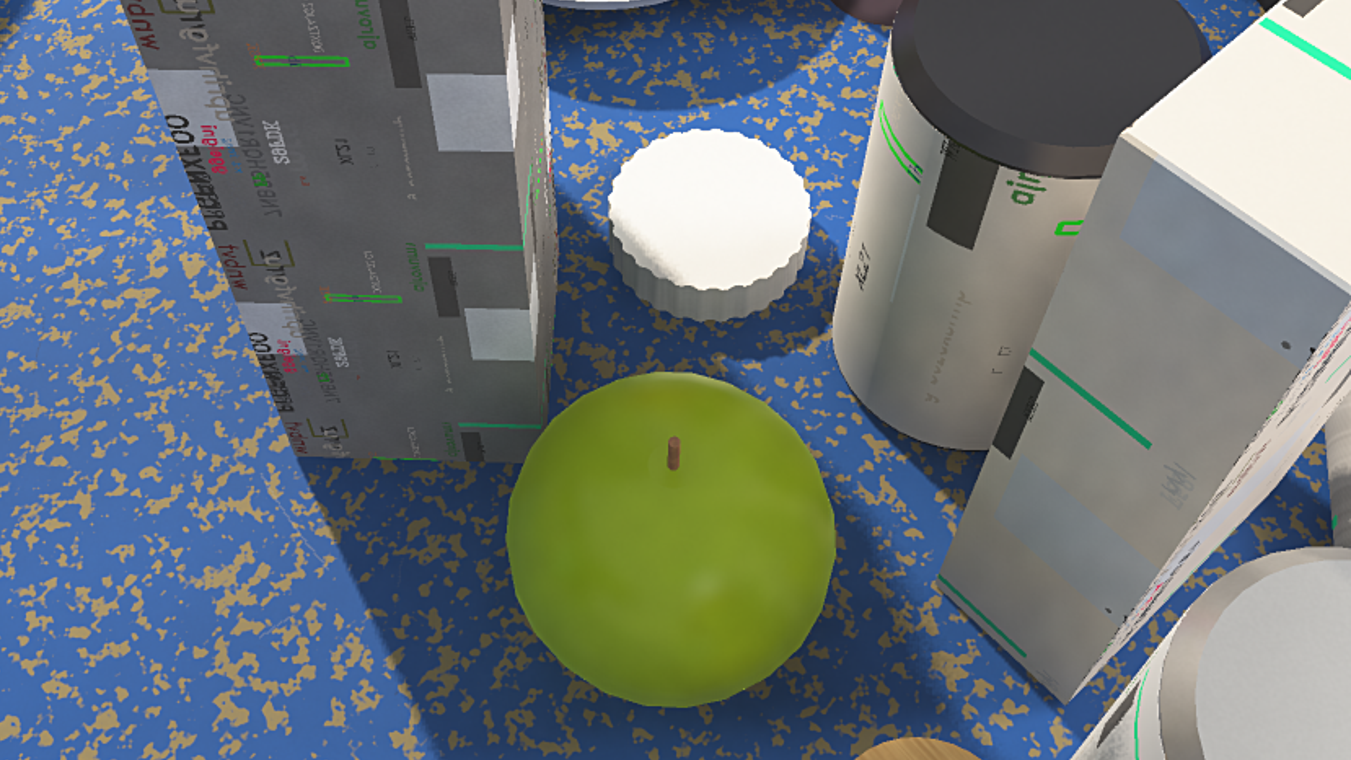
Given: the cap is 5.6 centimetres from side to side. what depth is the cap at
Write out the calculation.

Actual size = 5.6 cm (as stated)
Endpoints: (608, 225), (809, 225)
Size in pixels = 809 - 608 = 201 px
Focal length ~ 1470 px
Depth = focal length * actual size / size in pixels = 1470 * 5.6 / 201 = 41.0 cm
